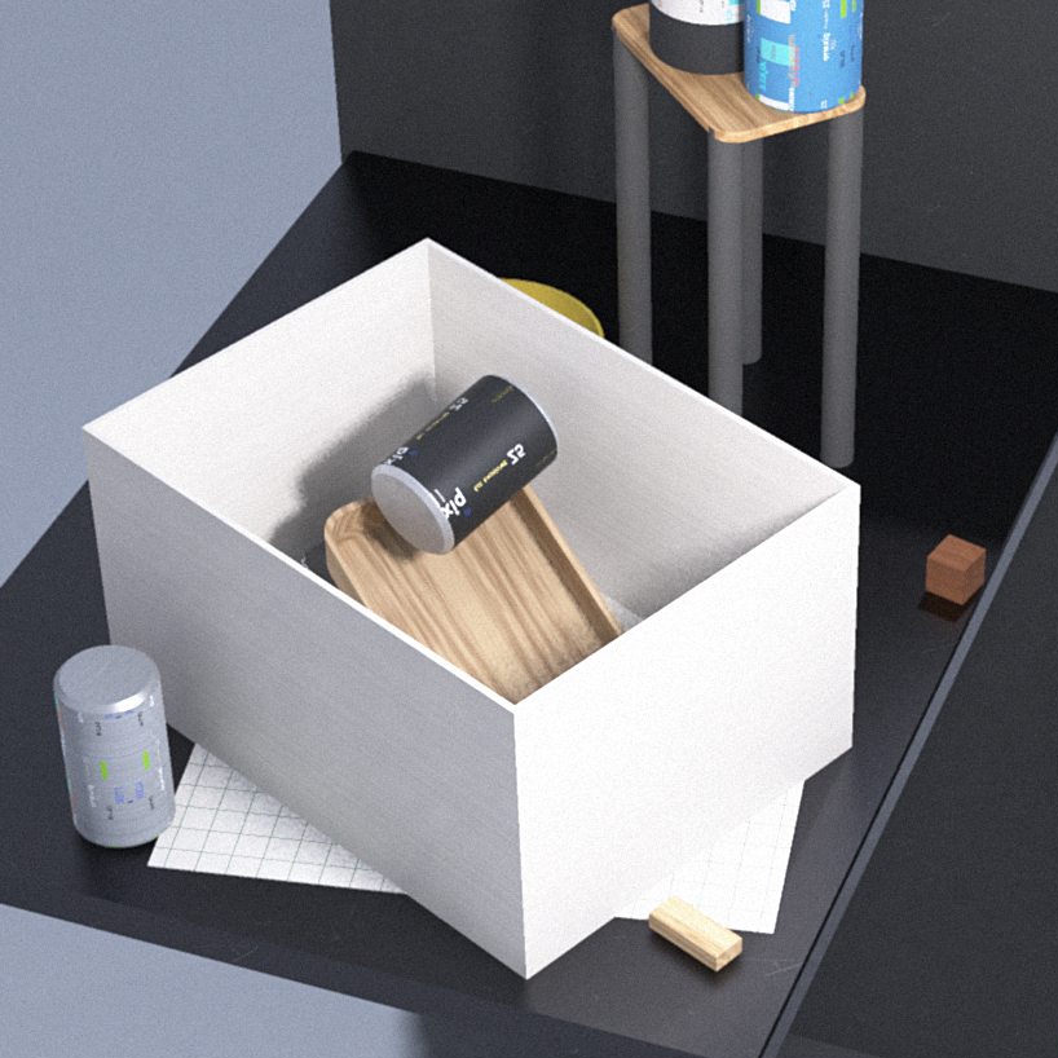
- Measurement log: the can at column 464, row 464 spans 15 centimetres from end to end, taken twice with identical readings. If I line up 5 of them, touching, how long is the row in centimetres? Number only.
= 75
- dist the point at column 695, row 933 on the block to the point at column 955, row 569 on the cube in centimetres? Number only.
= 47
